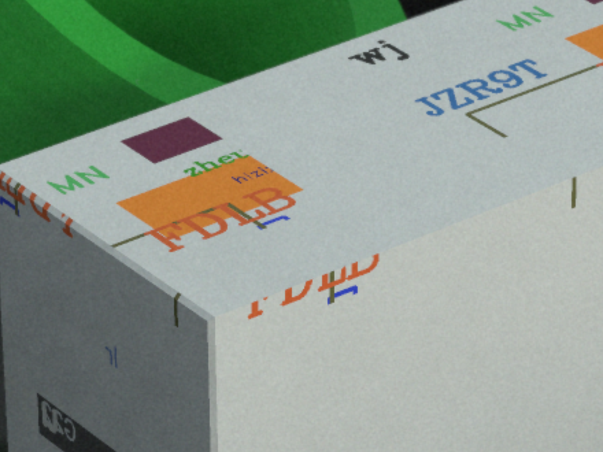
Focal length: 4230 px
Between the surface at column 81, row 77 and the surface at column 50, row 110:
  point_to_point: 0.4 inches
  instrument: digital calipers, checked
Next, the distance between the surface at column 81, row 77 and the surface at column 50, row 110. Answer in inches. 0.4 inches
